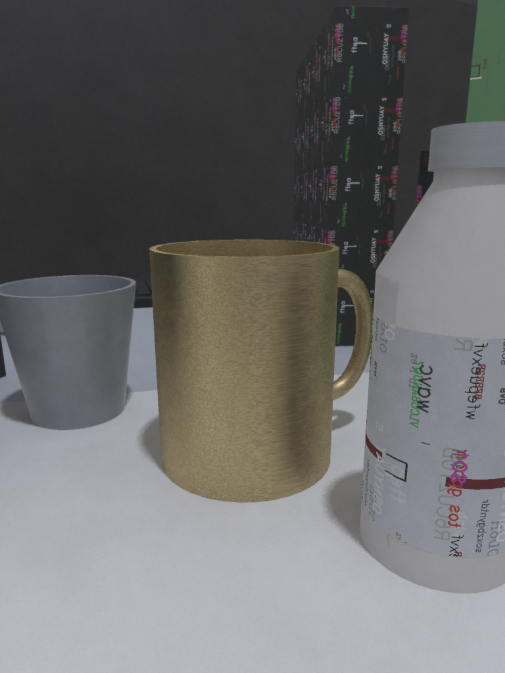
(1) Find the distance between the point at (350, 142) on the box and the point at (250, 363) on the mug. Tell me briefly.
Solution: I get 28.6 cm.
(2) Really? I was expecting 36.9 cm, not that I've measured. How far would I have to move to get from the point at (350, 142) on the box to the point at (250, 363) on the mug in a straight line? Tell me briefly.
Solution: I'd say 28.6 cm.
